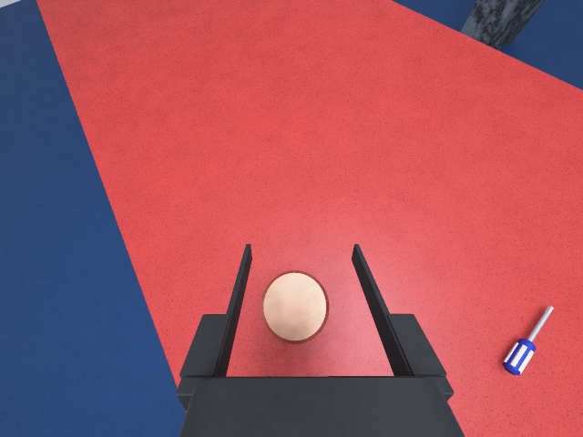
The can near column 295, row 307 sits 258 mm from the camera.
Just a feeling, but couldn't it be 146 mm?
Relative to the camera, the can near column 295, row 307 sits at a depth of 258 mm.
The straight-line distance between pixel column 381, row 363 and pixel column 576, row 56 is 2302 mm.
